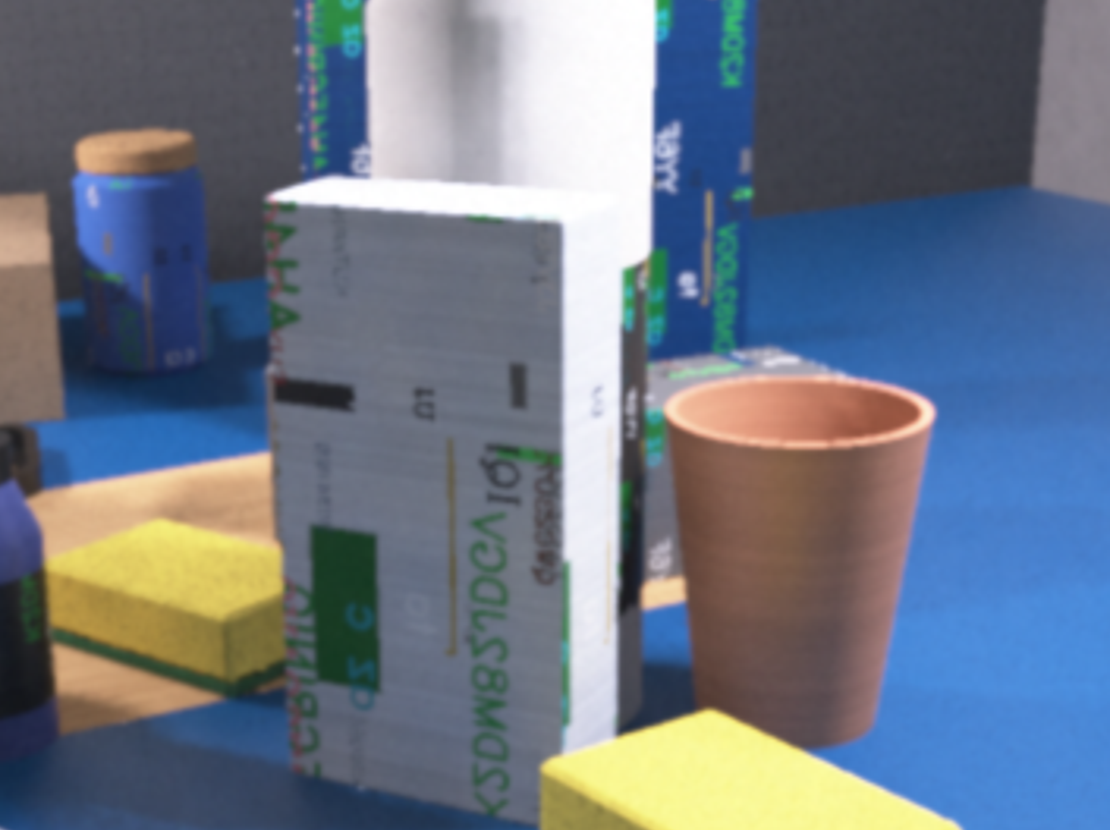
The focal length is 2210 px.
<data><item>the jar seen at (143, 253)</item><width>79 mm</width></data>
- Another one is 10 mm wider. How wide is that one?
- That would be 89 mm.
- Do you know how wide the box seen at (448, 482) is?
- 124 mm
